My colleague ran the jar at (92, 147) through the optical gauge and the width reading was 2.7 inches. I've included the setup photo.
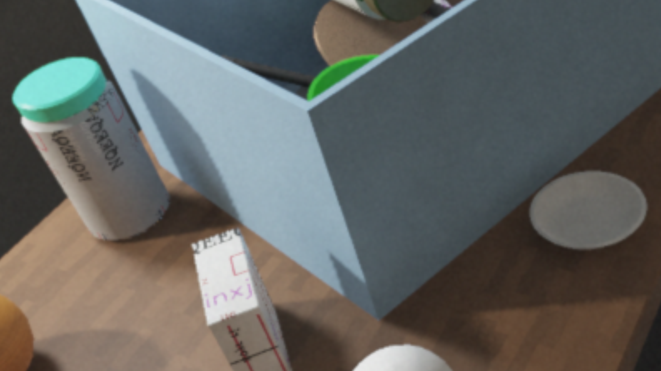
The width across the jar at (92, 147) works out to 2.7 inches.
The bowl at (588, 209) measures 3.1 inches across.
